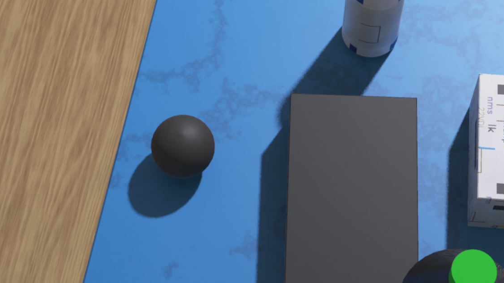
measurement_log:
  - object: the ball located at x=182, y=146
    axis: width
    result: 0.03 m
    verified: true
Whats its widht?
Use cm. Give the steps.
Physical size ~ 3.0 cm (as stated)
No estimate is needed, so the answer is 3.0 cm.
